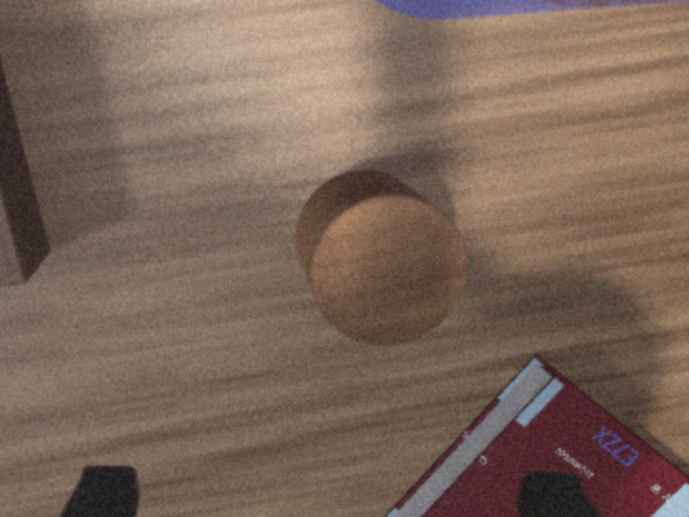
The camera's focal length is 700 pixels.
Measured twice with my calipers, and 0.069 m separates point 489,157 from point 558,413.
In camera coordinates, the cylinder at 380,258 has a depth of 0.149 m.
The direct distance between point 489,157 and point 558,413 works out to 0.069 m.
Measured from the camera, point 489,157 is 0.178 m away.
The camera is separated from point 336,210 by 0.149 m.
